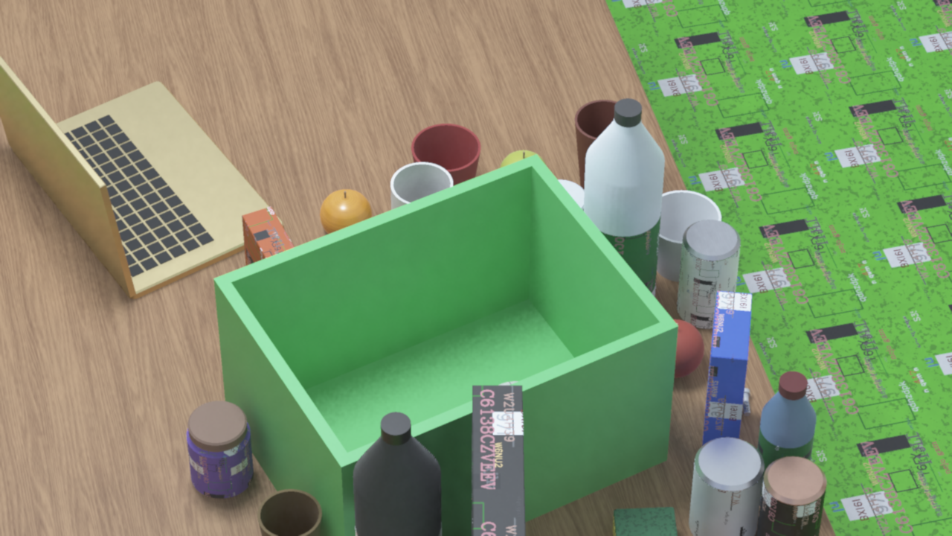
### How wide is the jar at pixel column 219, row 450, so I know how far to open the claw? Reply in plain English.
0.2 feet or so.

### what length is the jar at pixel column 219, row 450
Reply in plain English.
close to 0.4 feet

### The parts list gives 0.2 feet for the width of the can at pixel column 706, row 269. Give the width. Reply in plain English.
0.2 feet

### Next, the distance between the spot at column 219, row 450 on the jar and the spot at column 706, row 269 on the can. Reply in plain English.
1.8 feet

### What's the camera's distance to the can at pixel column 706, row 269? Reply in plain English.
That's 9.6 feet.

